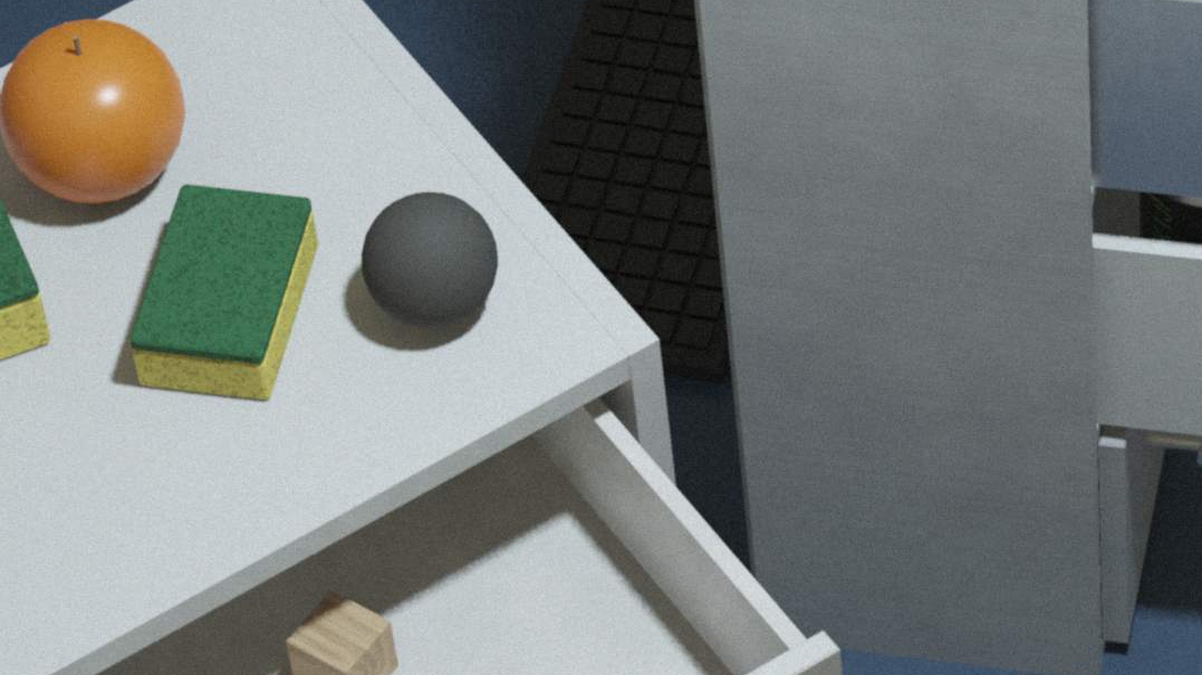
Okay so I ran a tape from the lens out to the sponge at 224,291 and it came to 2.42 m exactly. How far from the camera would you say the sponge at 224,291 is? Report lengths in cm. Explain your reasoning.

Depth ≈ 242.0 cm (as stated)
There's nothing to calculate: the depth is 242.0 cm.
